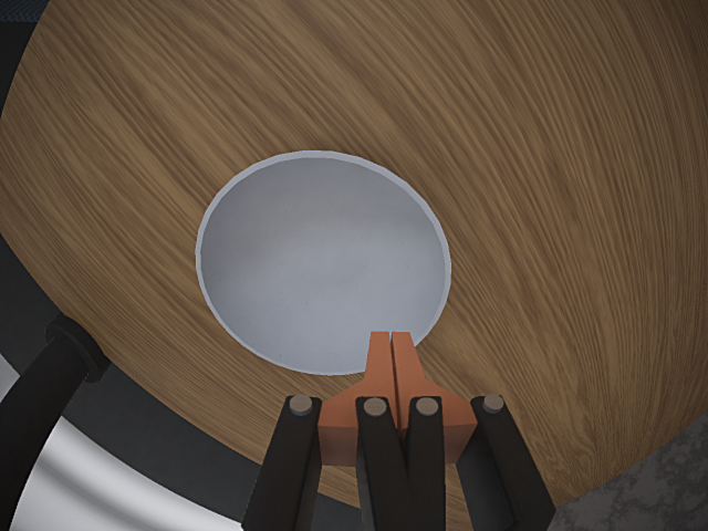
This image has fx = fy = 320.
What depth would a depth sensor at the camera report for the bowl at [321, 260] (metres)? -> 0.192
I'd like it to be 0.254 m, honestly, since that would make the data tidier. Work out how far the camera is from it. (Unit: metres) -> 0.192
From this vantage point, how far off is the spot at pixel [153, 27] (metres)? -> 0.123
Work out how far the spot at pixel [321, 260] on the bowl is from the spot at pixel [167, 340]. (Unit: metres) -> 0.167
